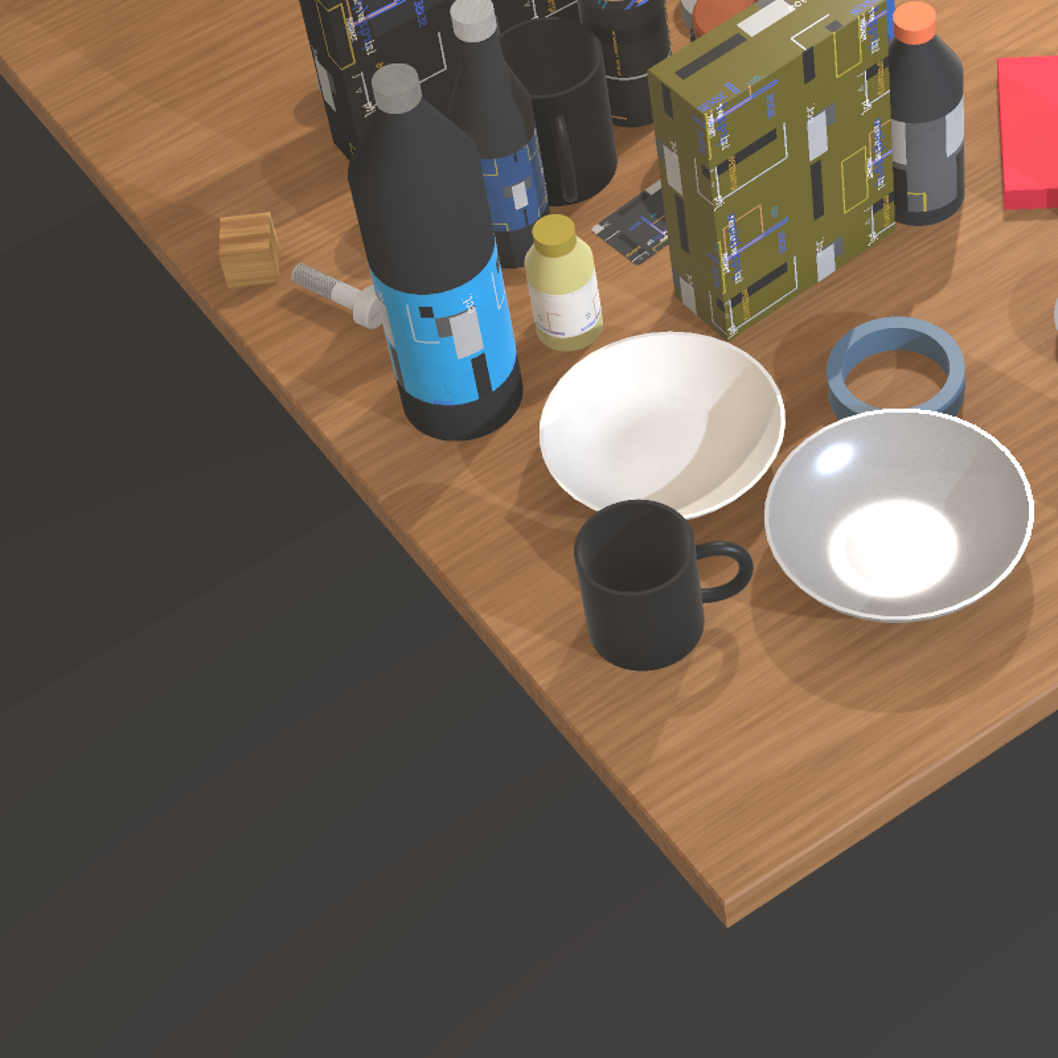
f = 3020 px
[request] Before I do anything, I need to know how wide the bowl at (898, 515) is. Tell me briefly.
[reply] The width of the bowl at (898, 515) is 0.18 m.
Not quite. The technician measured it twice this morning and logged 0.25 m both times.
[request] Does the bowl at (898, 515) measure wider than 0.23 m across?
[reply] yes
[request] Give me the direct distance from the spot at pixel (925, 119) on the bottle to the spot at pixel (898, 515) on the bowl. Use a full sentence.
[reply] The vector from the spot at pixel (925, 119) on the bottle to the spot at pixel (898, 515) on the bowl has a length of 0.41 m.
